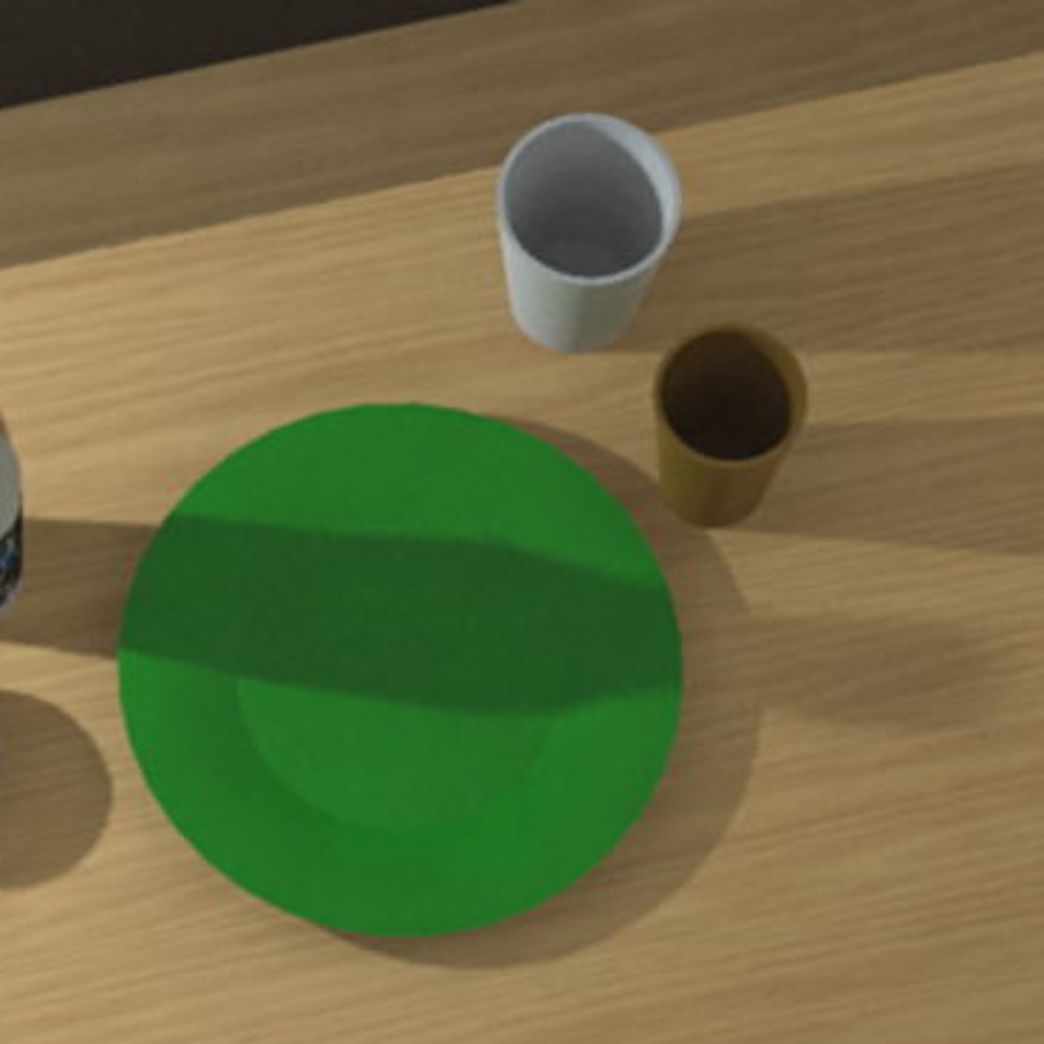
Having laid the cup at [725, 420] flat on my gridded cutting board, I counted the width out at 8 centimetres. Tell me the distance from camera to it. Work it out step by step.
Real size = 8.0 cm (from the question)
Opposite edges: (654, 425), (799, 425)
Apparent size = 799 - 654 = 145 px
Focal length ≈ 8420 px
Distance = focal length × real size / apparent size = 8420 × 8.0 / 145 = 464.6 cm
